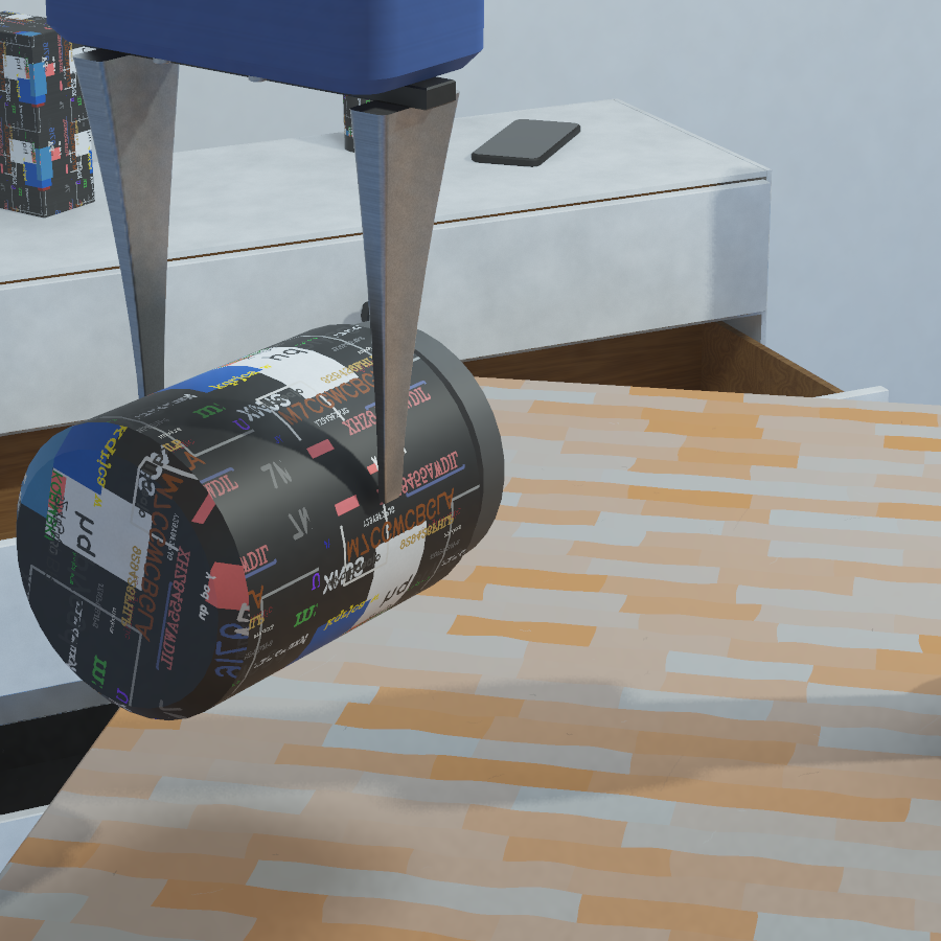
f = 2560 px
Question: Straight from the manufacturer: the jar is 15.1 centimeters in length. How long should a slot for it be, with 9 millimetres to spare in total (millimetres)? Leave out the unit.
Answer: 160

